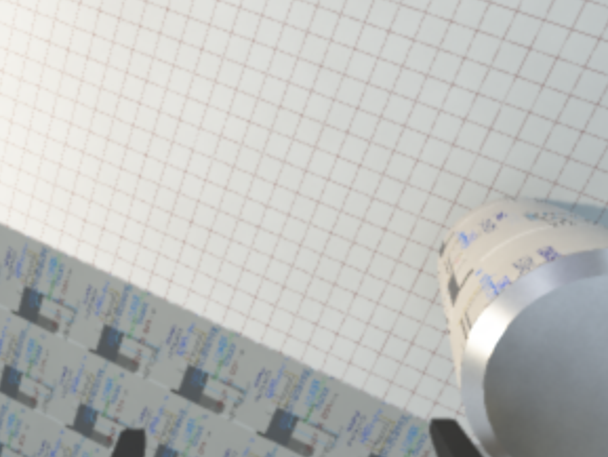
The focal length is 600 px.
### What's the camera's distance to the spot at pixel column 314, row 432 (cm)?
The camera sees the spot at pixel column 314, row 432 at a depth of 117.7 cm.

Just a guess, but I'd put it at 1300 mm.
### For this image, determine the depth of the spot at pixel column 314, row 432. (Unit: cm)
The depth of the spot at pixel column 314, row 432 is 117.7 cm.

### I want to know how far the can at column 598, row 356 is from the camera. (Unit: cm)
The can at column 598, row 356 has a depth from the camera of 11.7 cm.

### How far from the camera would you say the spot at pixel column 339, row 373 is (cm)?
The z-distance from the camera to the spot at pixel column 339, row 373 is 26.5 cm.

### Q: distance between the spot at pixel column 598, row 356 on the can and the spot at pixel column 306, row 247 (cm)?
Straight-line distance, the spot at pixel column 598, row 356 on the can to the spot at pixel column 306, row 247: 15.5 cm.

